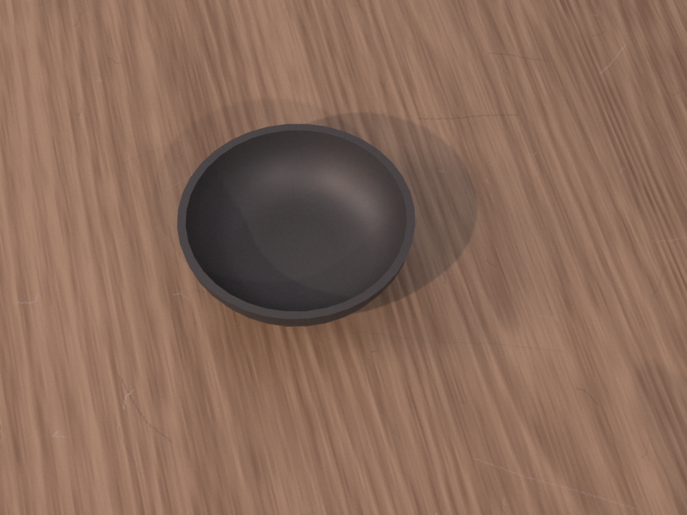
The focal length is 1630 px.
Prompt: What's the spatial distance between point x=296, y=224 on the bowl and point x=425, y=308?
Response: 5.7 centimetres.

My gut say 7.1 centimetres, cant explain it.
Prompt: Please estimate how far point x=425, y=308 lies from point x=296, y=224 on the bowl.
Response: 5.7 centimetres.

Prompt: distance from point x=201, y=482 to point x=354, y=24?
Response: 20.7 centimetres.

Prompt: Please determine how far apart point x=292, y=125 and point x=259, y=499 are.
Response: 13.8 centimetres.

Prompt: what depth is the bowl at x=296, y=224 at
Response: 59 centimetres.

